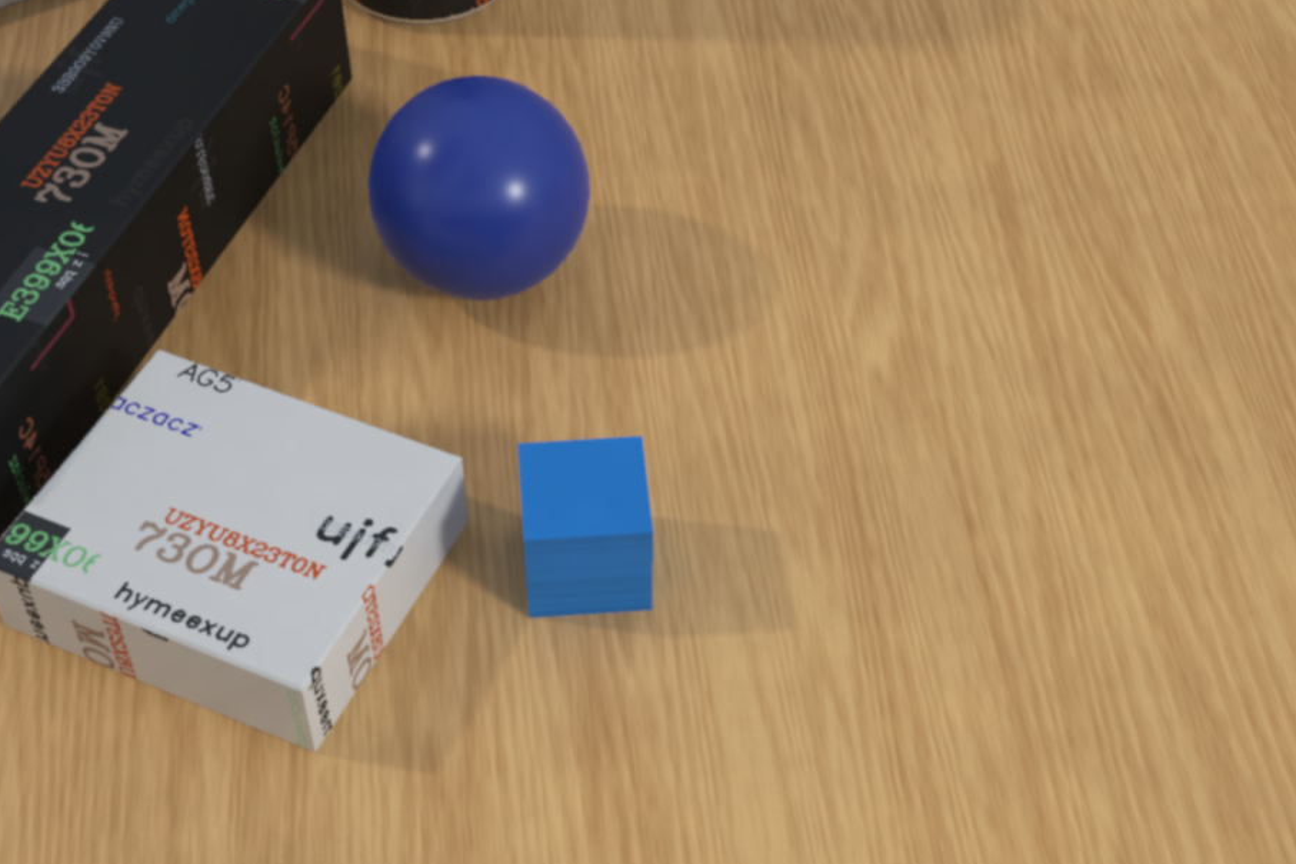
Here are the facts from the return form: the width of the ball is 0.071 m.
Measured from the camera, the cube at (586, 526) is 0.599 m away.
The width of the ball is 0.071 m.
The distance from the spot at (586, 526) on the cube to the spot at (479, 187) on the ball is 0.125 m.
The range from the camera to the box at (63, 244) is 0.65 m.
